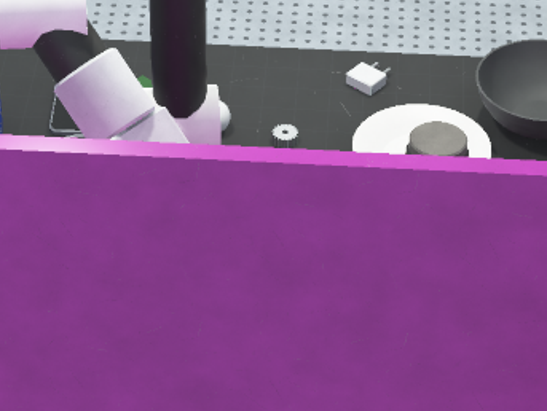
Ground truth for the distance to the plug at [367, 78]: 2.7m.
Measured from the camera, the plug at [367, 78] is 2.7m away.
